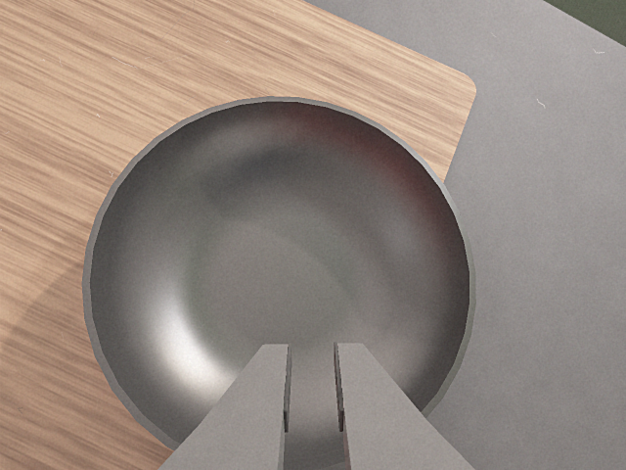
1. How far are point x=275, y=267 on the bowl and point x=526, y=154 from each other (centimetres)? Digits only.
17.7
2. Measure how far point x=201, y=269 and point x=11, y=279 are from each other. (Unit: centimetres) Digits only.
8.9
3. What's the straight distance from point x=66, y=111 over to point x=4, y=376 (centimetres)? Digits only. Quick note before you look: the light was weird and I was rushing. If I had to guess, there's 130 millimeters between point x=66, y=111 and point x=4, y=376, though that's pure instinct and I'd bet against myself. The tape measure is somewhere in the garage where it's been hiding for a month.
13.9
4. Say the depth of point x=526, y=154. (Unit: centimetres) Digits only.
26.6
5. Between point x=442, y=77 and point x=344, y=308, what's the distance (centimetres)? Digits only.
16.8
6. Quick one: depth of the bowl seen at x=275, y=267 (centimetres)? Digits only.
21.5
